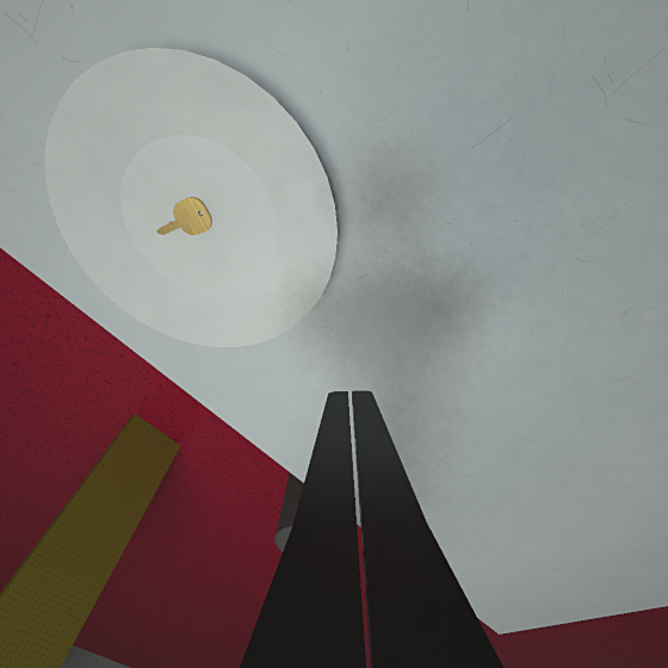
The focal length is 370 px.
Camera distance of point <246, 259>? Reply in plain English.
11.3 inches, roughly.

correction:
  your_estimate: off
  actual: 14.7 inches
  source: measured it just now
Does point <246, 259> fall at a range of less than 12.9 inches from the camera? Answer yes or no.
No

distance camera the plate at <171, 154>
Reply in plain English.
Depth: 12.8 inches.

